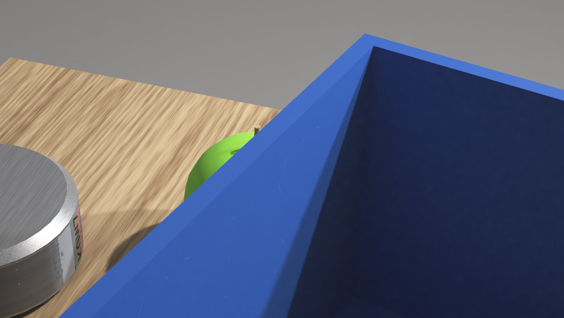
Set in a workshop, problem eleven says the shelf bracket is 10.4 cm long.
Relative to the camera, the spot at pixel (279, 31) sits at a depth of 210 cm.
